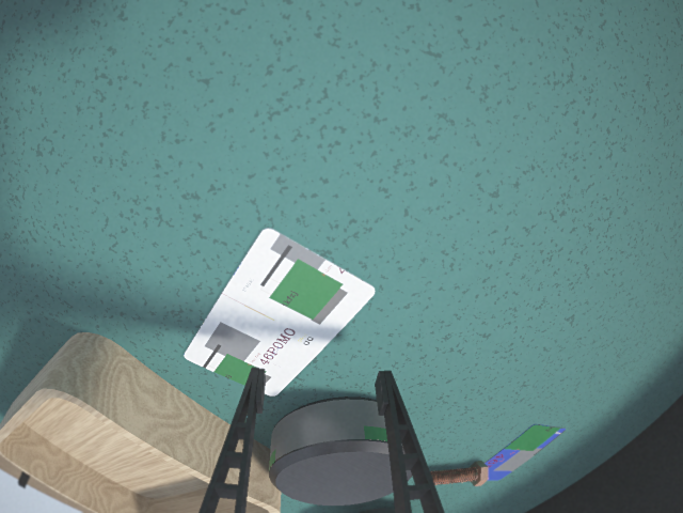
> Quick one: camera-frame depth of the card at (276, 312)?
154 millimetres
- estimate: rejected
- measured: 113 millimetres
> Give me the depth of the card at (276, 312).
113 millimetres
